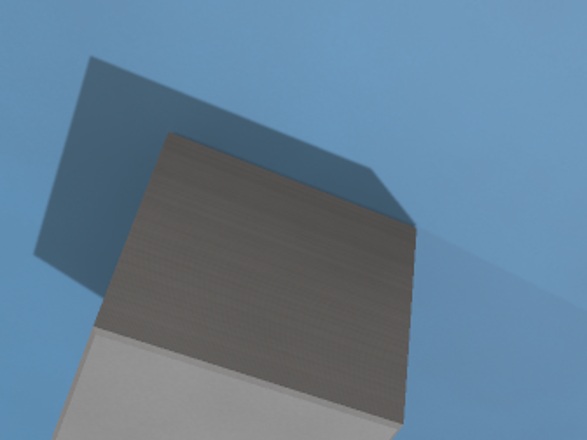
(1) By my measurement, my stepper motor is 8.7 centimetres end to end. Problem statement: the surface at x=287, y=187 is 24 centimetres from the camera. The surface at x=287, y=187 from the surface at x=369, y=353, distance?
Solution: 4.9 centimetres
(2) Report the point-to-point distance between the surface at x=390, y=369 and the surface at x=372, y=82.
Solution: 6.4 centimetres
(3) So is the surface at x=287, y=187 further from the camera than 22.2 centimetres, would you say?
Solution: Yes
